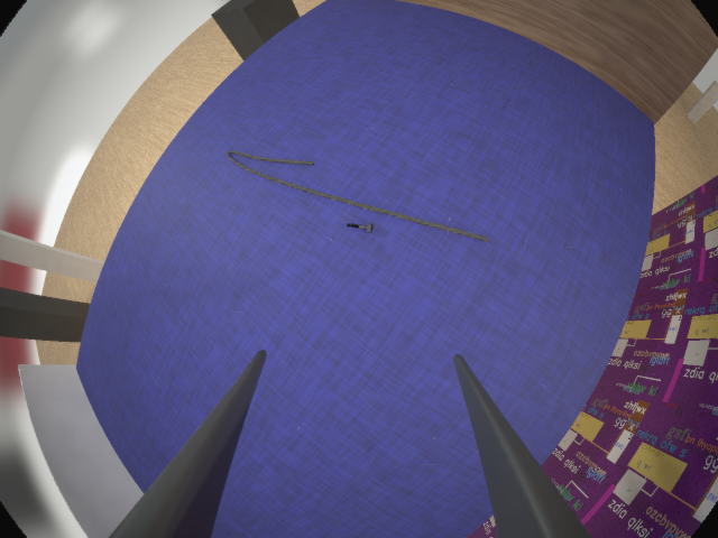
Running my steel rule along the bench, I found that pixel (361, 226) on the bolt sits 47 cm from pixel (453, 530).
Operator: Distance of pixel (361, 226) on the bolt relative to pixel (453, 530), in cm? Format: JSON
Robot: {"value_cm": 47}
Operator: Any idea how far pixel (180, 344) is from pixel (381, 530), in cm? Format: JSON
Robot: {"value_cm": 44.6}
